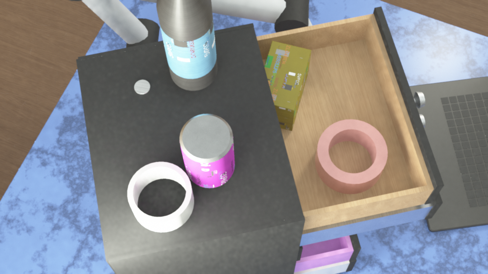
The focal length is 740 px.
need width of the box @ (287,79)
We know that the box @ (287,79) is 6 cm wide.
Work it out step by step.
Real span = 6.0 cm (from the question)
Answer: 6.0 cm
